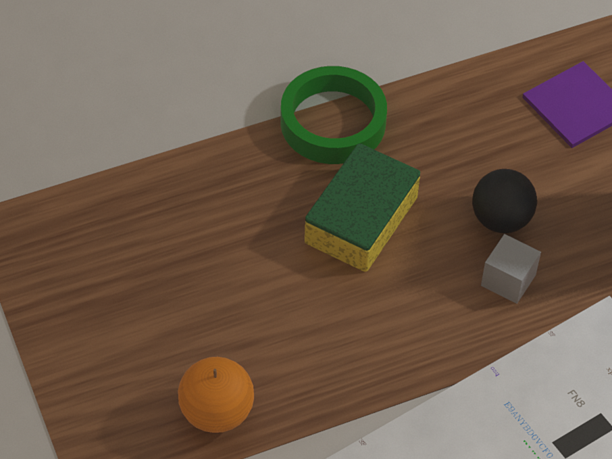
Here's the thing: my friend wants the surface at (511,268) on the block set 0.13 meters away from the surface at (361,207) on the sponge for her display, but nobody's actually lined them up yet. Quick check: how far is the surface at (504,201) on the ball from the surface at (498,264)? 0.06 meters
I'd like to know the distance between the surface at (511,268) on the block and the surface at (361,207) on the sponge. 0.14 meters
